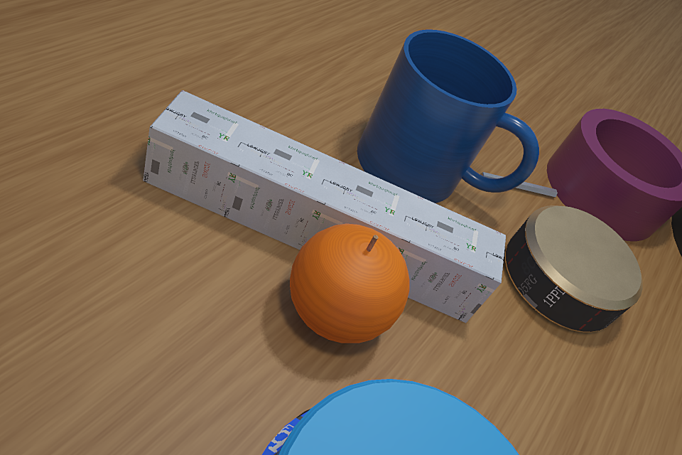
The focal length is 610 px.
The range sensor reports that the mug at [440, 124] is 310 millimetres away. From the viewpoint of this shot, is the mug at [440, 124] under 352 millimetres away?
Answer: yes
